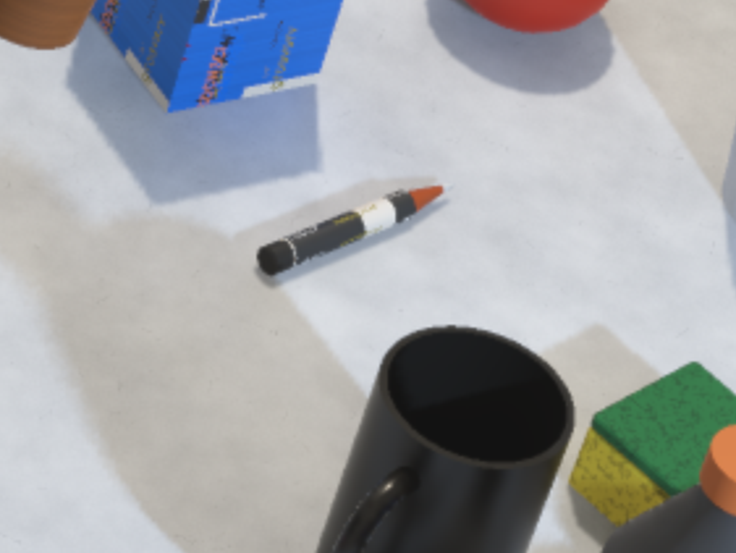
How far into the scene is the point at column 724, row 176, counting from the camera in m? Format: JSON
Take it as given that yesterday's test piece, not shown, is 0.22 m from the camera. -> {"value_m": 2.1}
